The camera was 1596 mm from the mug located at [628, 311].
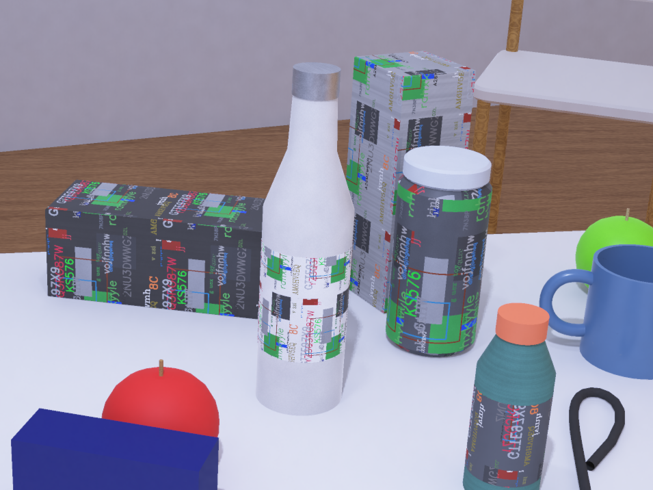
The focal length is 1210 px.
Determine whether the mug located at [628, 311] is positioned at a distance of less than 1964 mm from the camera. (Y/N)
Y
